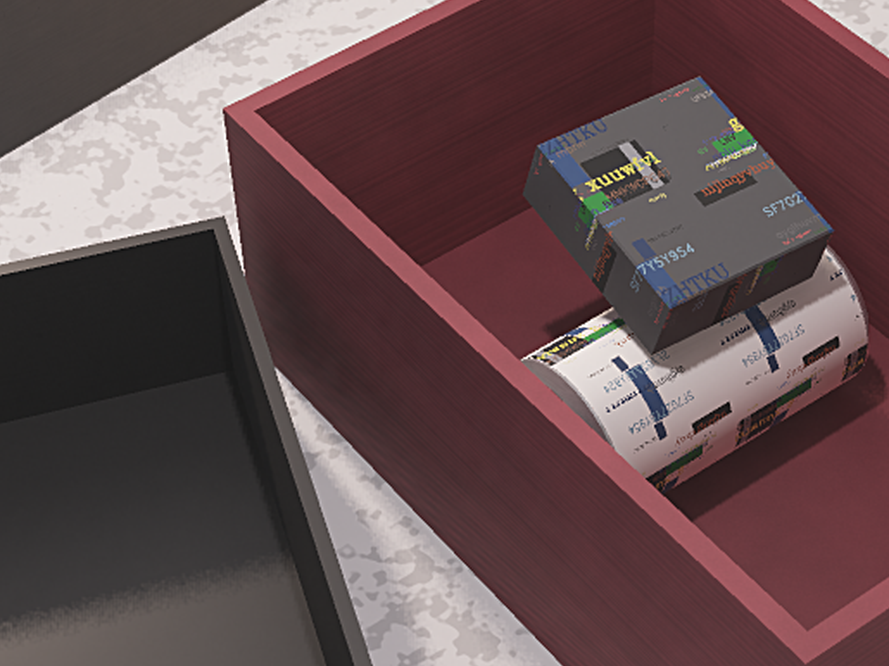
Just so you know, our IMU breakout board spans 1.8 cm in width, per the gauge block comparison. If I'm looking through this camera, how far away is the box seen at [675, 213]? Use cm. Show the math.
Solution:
Actual size ≈ 7.8 cm
Endpoints: (590, 278), (758, 144)
Size in pixels = √((758 - 590)² + (278 - 144)²) = 215 px
Focal length ≈ 2320 px
Distance = focal length · actual size / size in pixels = 2320 · 7.8 / 215 = 84.2 cm
